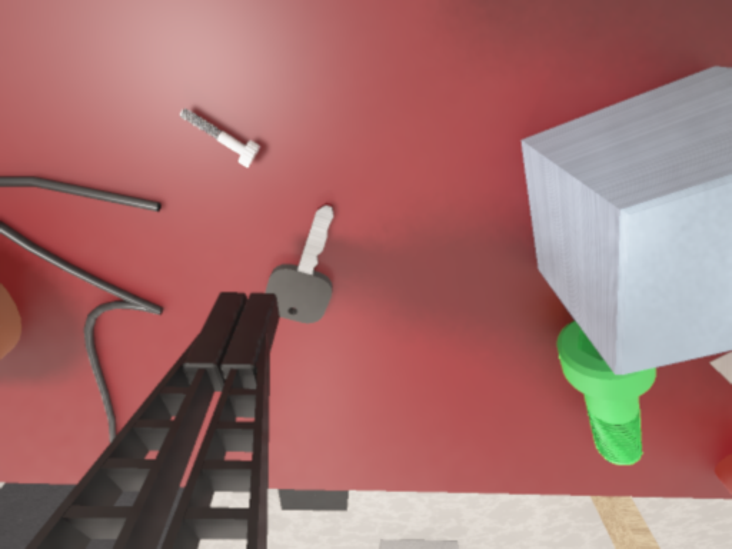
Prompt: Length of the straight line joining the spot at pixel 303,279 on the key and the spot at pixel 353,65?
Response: 71 mm

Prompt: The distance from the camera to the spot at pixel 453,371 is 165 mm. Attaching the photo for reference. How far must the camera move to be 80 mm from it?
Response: 85 mm

